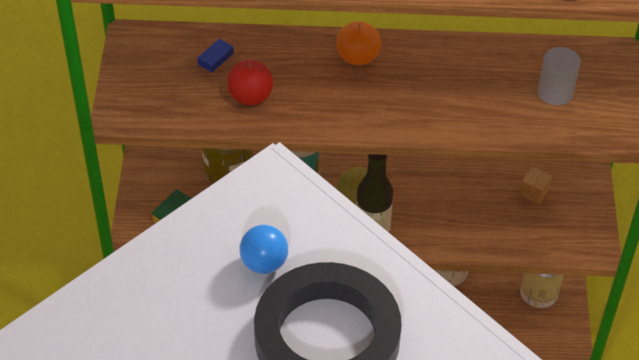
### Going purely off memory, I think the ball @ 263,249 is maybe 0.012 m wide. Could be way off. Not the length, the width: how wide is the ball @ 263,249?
0.039 m

